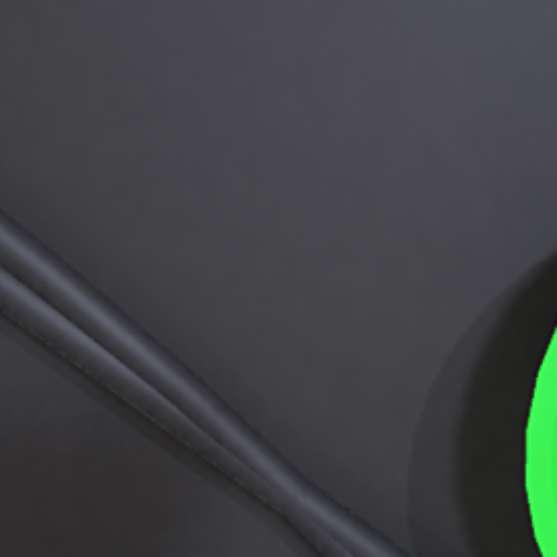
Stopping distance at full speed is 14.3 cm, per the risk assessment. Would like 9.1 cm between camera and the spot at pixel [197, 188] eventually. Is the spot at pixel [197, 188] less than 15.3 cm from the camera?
Yes.

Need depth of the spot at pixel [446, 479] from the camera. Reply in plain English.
It's roughly 13.1 cm from the lens.

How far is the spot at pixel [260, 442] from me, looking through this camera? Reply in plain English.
Its depth is about 12.7 cm.

